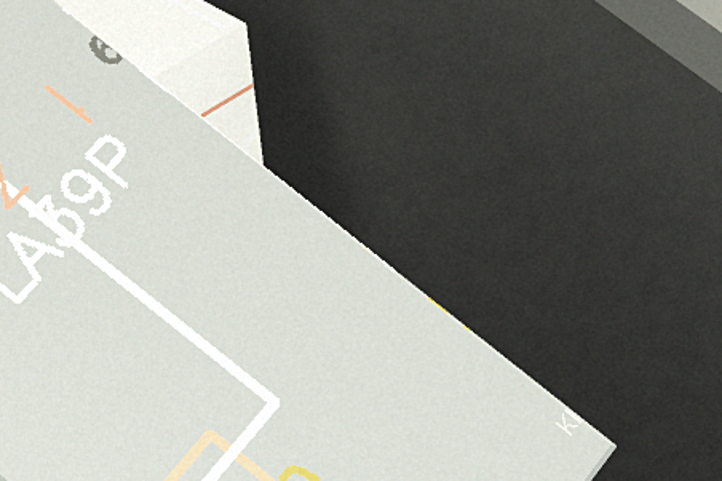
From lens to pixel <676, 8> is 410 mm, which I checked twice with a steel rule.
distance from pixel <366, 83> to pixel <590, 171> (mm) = 57
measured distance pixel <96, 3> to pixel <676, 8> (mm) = 123
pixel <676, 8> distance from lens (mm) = 410
